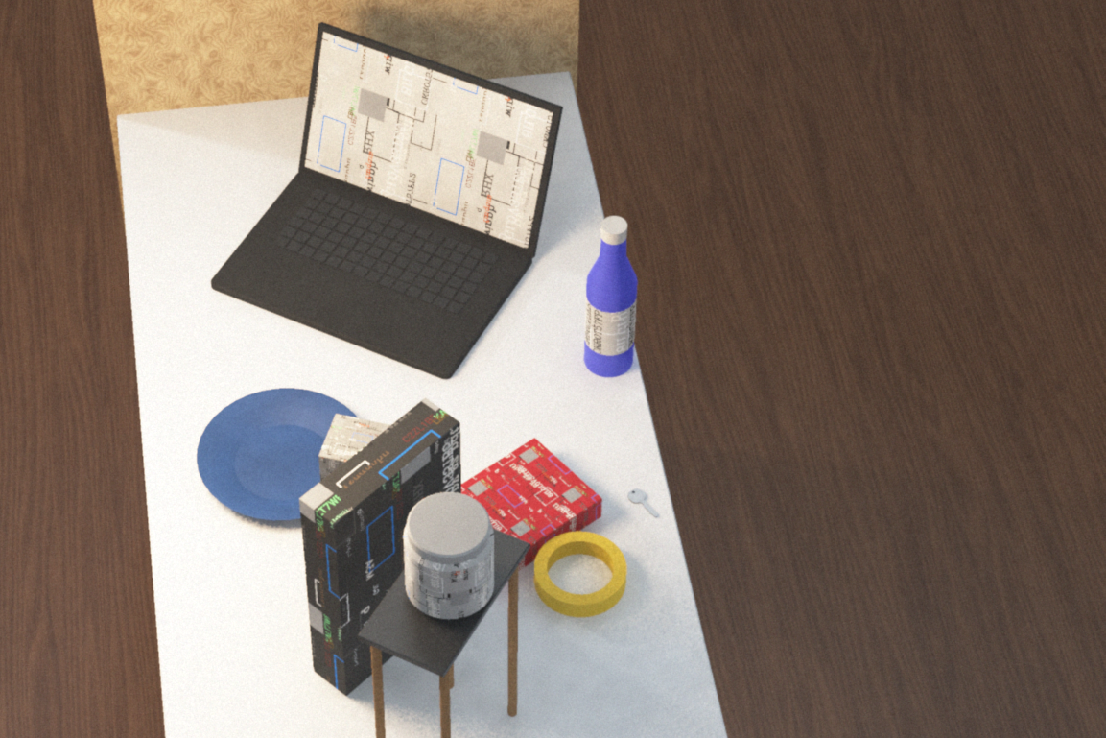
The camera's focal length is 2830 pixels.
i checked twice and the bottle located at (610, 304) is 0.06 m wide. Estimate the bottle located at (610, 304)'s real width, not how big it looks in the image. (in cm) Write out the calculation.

Real span = 6.0 cm (from the question)
Answer: 6.0 cm
